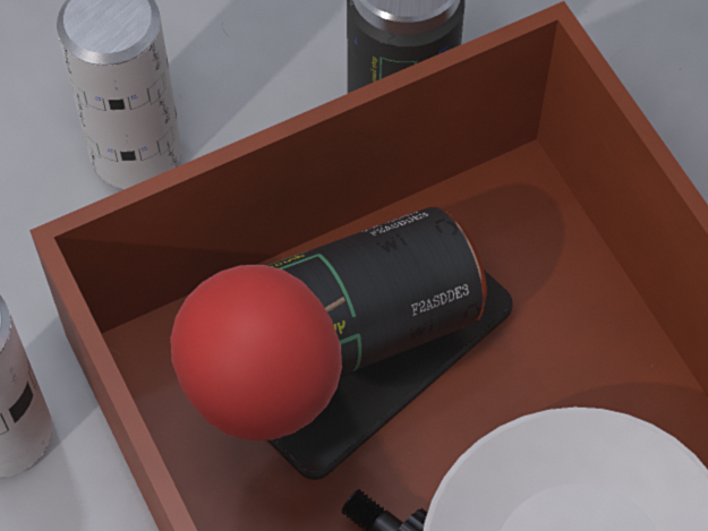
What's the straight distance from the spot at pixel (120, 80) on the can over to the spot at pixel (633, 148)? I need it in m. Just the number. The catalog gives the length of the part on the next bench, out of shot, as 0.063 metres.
0.264
